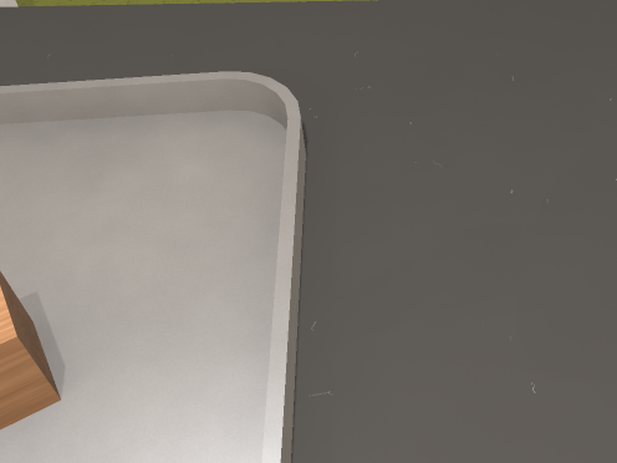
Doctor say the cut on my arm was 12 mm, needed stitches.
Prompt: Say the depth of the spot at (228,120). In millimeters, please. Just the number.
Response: 361

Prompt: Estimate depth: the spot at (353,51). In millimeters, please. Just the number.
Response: 392

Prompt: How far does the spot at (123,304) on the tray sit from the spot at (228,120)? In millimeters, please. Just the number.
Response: 111

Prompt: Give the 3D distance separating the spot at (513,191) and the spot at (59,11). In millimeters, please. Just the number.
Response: 290

